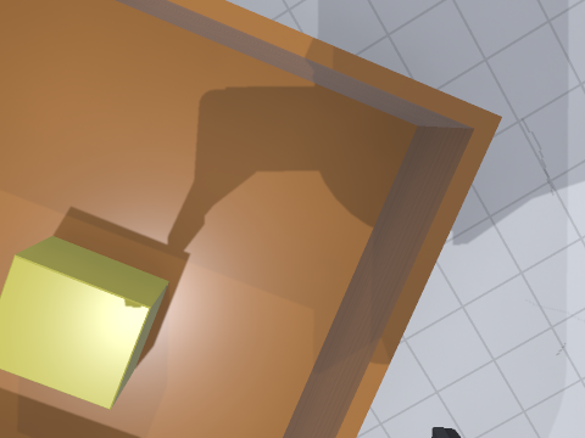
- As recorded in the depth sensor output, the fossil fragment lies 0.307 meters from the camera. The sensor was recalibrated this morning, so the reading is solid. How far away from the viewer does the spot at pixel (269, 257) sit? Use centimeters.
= 18.5
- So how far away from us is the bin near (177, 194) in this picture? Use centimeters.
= 18.1
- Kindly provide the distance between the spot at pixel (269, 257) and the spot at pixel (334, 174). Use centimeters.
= 3.3
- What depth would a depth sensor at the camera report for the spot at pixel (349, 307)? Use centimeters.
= 17.5
